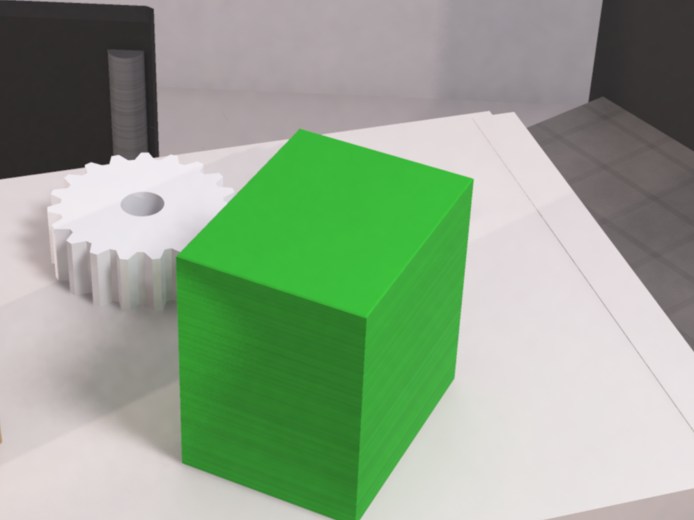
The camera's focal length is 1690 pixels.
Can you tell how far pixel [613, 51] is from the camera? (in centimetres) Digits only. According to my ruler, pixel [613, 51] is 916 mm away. 91.6
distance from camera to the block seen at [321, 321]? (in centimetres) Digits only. 33
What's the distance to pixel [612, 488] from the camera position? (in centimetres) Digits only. 37
